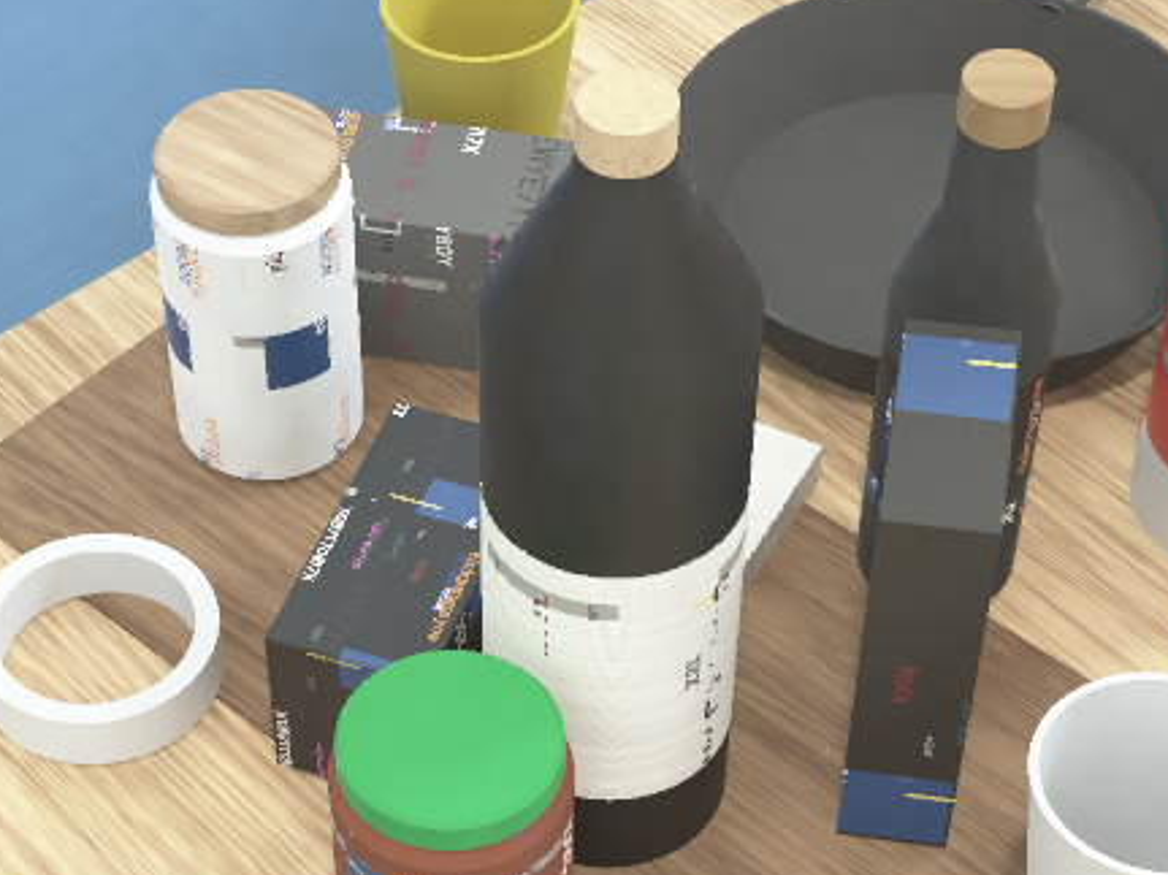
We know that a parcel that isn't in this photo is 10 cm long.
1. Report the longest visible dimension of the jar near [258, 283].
About 15.3 cm.
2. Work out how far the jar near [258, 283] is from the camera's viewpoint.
About 113.3 cm.
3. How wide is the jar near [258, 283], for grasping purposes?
About 7.1 cm.
